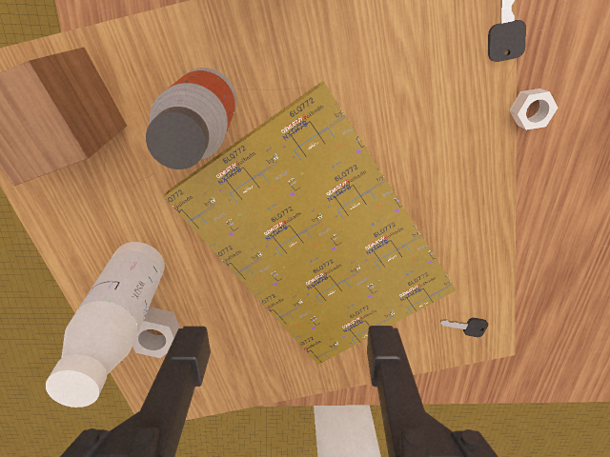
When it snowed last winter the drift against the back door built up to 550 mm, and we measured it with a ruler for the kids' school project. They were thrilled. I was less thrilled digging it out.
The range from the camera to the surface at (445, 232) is 383 mm.
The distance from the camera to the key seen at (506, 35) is 308 mm.
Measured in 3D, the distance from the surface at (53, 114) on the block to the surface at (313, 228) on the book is 196 mm.
